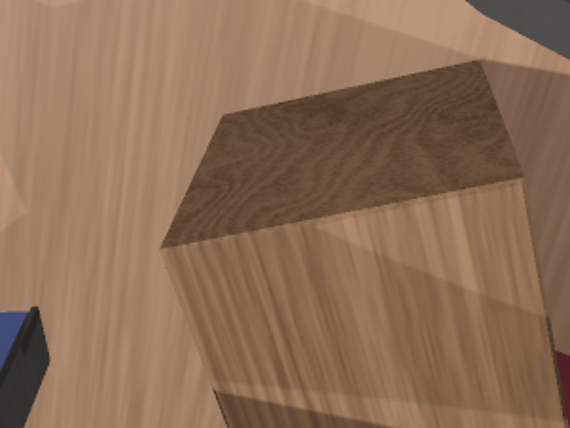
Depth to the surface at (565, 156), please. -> approx. 16.8 centimeters
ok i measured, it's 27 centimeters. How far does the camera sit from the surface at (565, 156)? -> 27 centimeters
